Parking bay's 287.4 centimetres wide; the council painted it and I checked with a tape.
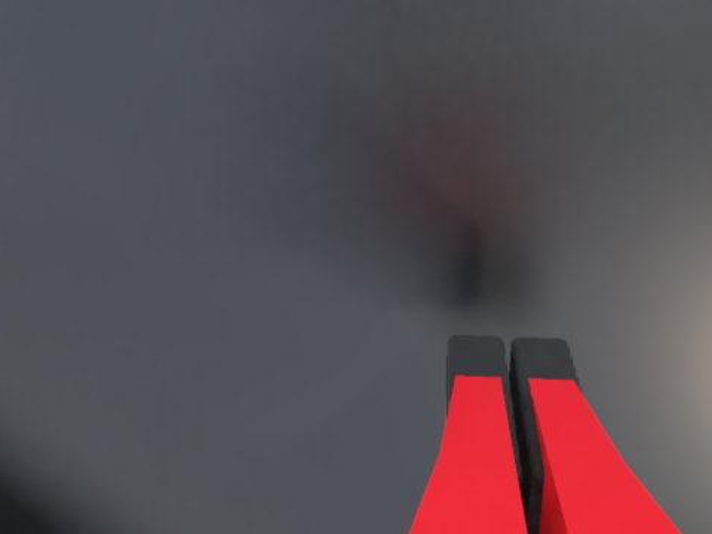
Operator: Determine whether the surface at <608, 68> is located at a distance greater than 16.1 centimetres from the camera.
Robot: No
